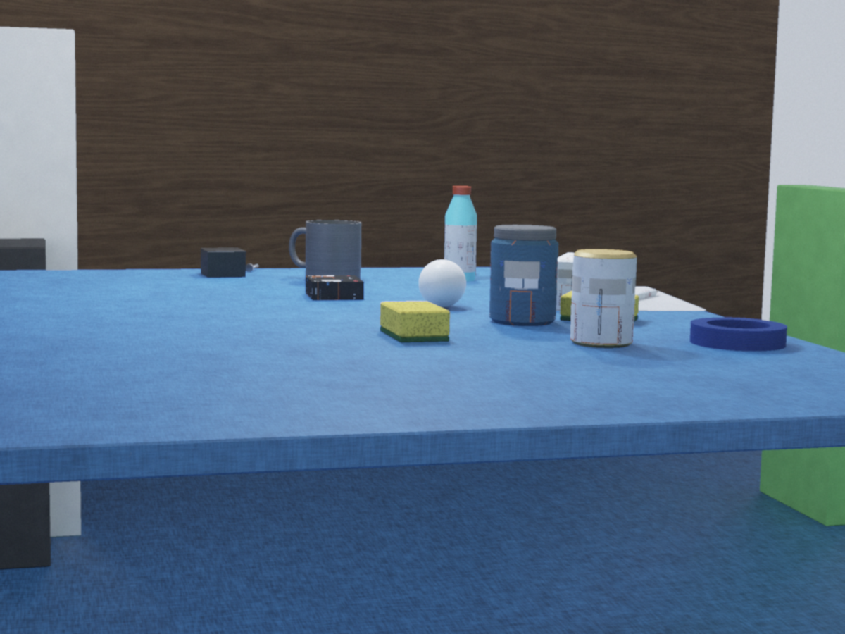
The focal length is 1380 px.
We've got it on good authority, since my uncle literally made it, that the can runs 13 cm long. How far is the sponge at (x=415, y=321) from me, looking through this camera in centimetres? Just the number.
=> 185
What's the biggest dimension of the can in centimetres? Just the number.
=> 13
